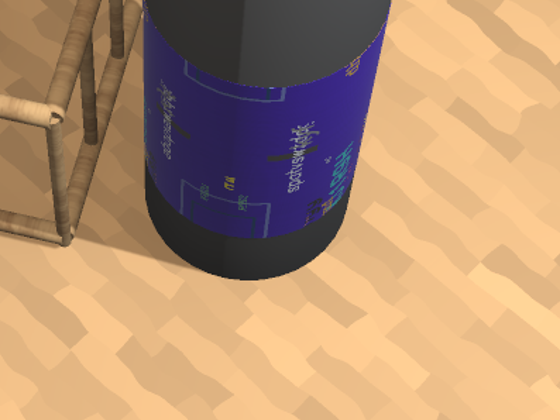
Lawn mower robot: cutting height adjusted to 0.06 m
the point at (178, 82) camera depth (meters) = 0.63
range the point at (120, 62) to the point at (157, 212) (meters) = 0.08
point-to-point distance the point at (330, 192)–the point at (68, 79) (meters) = 0.12
